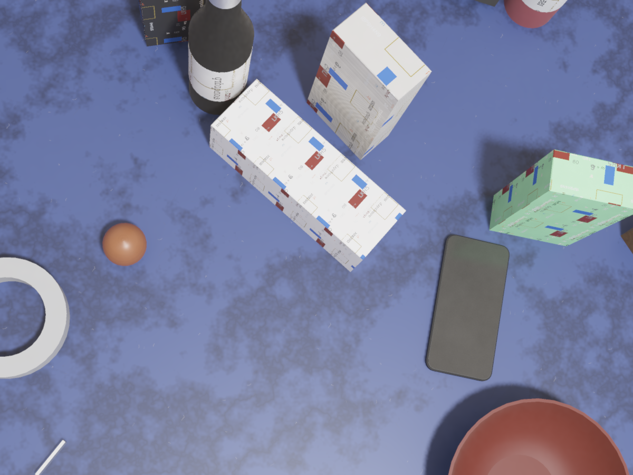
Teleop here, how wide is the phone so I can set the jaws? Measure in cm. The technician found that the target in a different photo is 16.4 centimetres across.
7.1
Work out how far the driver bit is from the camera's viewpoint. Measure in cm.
83.2
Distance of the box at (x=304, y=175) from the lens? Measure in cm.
85.7
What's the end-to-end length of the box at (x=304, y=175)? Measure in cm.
19.7
